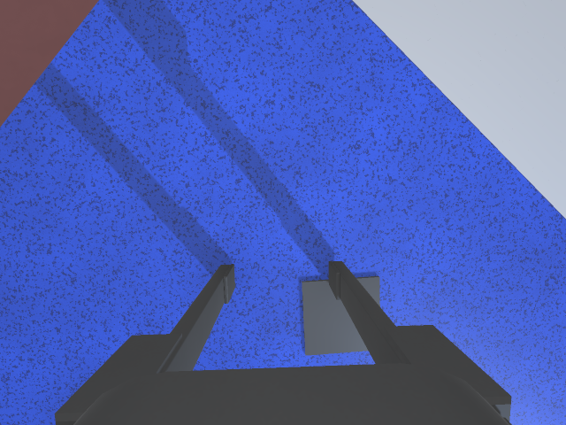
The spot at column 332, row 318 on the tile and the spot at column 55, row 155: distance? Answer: 0.208 m
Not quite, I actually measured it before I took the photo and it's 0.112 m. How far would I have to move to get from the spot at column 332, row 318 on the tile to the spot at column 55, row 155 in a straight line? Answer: 0.112 m
